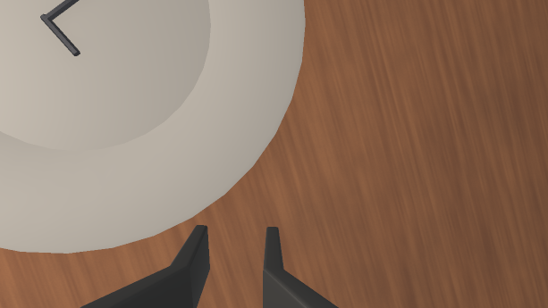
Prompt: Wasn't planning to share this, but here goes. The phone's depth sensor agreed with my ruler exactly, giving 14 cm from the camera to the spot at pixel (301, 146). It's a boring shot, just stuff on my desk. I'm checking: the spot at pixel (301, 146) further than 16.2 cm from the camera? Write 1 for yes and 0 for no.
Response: 0

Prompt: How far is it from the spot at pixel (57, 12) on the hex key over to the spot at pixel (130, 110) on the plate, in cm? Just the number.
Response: 4.8

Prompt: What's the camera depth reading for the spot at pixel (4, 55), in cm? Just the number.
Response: 12

